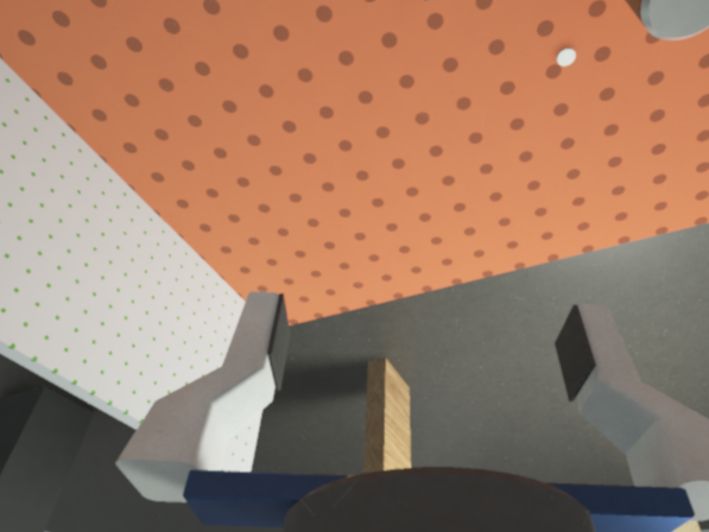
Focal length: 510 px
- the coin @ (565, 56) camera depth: 50.8 centimetres.
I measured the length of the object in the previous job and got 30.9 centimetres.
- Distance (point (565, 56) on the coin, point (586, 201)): 21 centimetres.
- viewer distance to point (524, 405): 235.5 centimetres.
